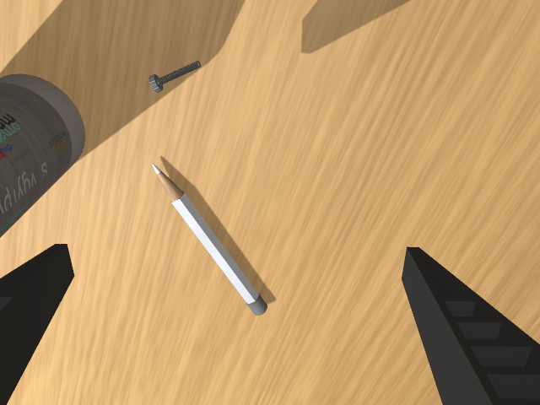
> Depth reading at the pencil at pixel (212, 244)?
Depth: 226 mm.
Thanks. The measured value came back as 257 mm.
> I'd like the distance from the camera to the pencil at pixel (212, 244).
The depth is 257 mm.
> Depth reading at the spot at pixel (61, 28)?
That's 215 mm.
